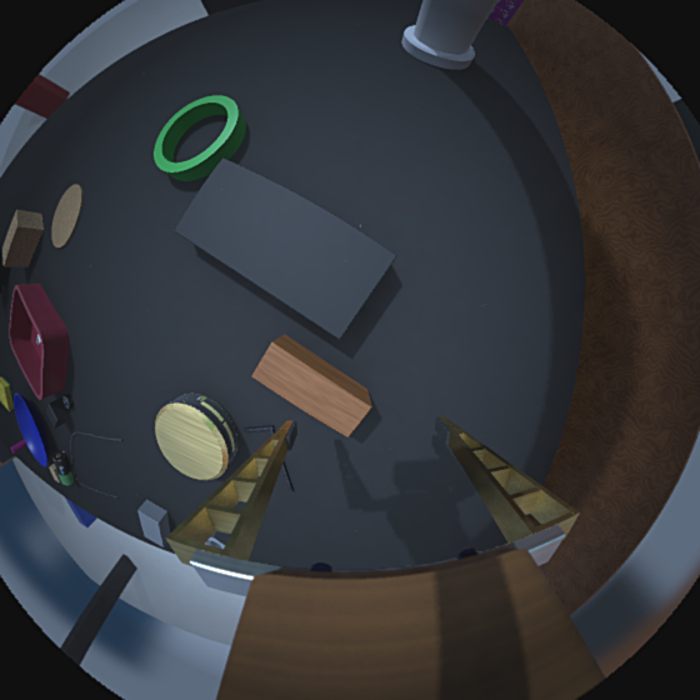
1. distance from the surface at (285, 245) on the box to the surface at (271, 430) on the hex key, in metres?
roughly 0.162 m
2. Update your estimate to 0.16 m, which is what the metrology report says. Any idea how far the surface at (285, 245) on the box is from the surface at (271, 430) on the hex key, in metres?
0.16 m
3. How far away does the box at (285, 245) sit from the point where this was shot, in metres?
roughly 0.169 m
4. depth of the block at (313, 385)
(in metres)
roughly 0.177 m
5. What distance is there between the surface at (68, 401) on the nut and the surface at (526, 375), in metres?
roughly 0.598 m
